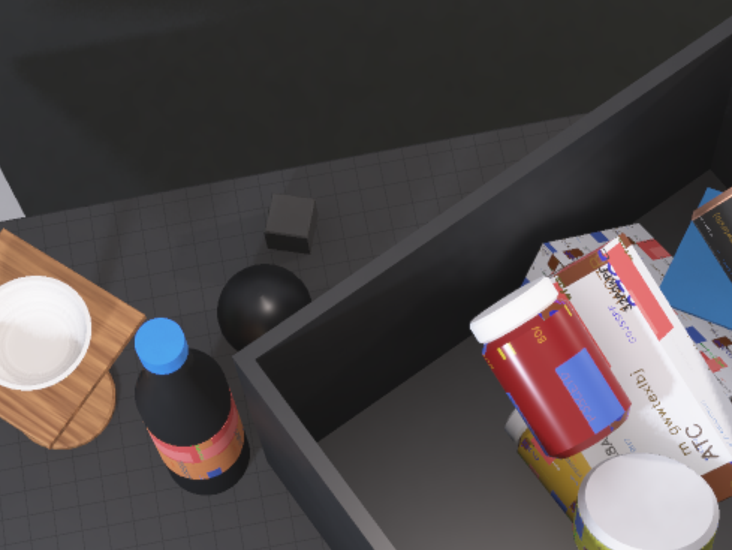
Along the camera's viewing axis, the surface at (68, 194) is 1929 millimetres out.
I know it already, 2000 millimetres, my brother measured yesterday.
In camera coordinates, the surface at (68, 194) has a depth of 2000 millimetres.
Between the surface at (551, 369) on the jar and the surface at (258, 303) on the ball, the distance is 275 millimetres.
